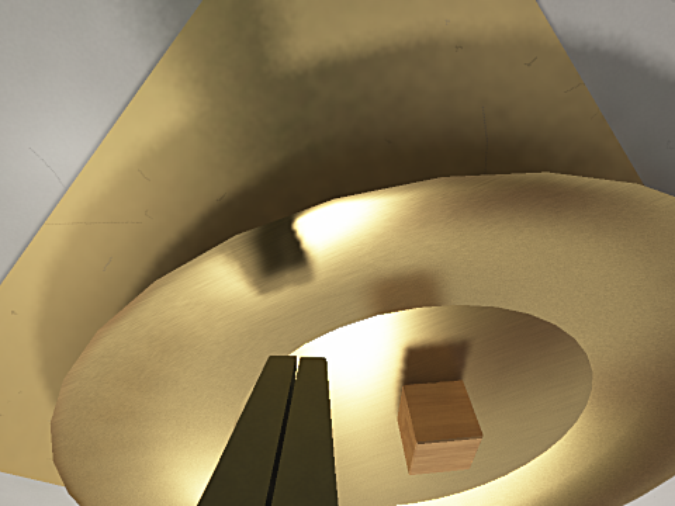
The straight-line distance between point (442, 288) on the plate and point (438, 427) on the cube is 5.4 cm.
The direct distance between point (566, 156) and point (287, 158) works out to 7.4 cm.
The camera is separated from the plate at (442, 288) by 12.8 cm.
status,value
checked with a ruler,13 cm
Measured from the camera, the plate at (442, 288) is 13 cm away.
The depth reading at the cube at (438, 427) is 15 cm.
